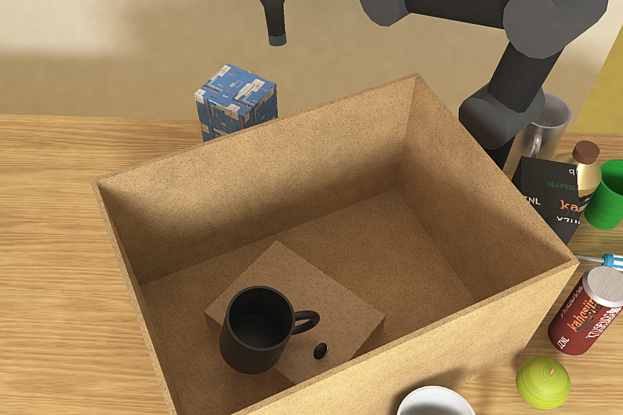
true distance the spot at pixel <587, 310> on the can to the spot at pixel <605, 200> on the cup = 0.212 m.
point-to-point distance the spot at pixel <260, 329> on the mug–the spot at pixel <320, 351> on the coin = 0.076 m.
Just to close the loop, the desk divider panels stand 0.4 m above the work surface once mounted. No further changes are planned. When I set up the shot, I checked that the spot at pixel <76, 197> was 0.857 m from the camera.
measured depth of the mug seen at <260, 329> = 0.687 m.
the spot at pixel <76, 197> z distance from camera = 0.857 m.
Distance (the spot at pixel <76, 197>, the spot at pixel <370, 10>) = 0.46 m.
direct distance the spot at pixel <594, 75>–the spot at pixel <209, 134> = 0.82 m.
